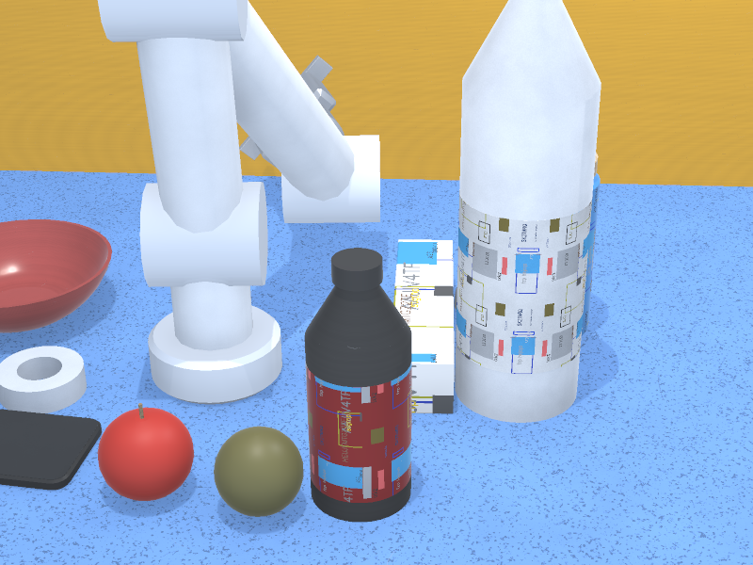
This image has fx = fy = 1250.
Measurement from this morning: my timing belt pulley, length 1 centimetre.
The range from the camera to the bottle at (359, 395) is 73 centimetres.
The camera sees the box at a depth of 91 centimetres.
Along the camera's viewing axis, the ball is 75 centimetres out.
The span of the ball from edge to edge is 5 centimetres.
